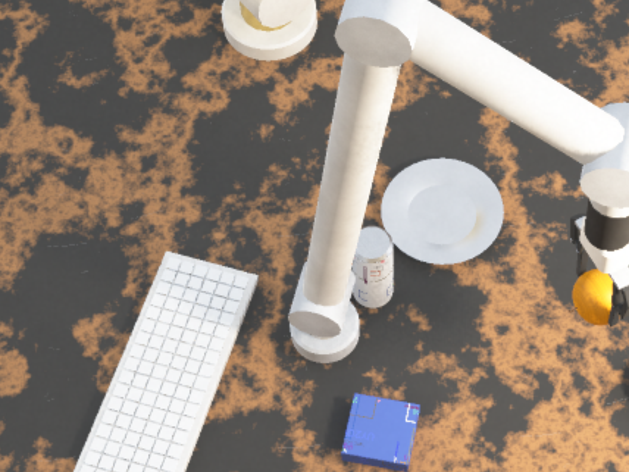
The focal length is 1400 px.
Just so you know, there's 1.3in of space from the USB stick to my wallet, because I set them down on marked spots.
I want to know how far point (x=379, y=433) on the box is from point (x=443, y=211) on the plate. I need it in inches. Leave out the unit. 13.5
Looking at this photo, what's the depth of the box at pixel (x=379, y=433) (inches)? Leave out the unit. 68
